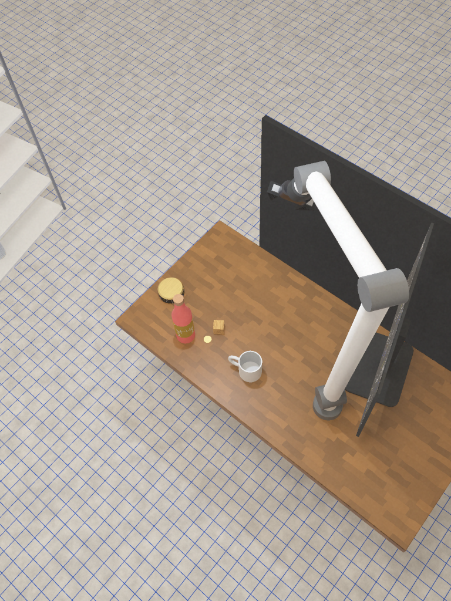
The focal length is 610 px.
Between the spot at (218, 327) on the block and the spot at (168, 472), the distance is 33 in.
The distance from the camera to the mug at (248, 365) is 73.6 in.
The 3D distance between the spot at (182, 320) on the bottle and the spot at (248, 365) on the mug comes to 10 in.
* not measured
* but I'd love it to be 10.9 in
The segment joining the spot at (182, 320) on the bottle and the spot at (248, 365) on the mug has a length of 10 in.
